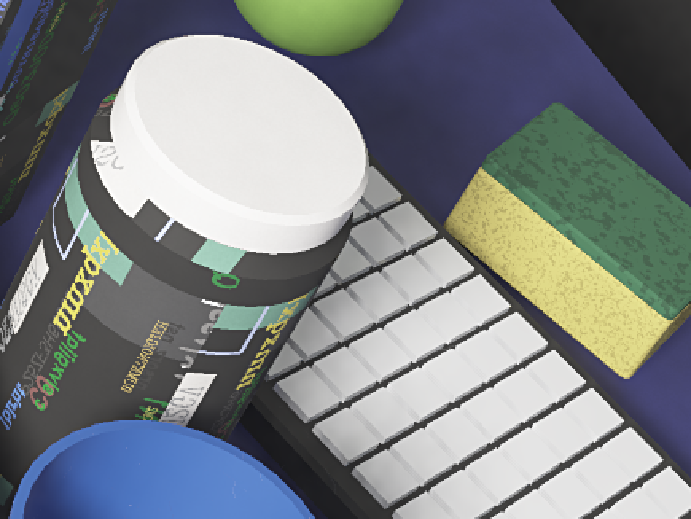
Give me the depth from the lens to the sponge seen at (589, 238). 889 mm.
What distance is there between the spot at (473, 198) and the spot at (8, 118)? 215 mm.
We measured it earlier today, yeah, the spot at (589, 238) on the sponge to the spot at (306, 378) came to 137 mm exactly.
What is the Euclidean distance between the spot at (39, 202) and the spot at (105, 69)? 84 mm.
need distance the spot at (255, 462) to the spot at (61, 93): 171 mm.
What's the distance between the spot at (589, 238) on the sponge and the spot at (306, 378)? 137 mm.
